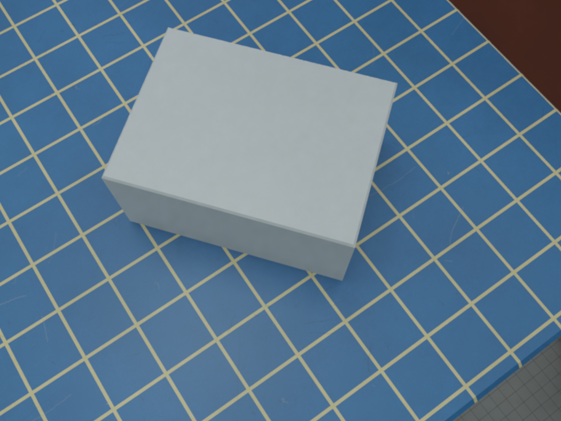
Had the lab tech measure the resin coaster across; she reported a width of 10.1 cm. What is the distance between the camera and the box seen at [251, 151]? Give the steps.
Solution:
True size ≈ 9.3 cm
Opposite edges: (127, 118), (371, 182)
Size in pixels = √((371 − 127)² + (182 − 118)²) = 252 px
Focal length ≈ 590 px
Distance = focal length × true size ÷ size in pixels = 590 × 9.3 ÷ 252 = 21.8 cm
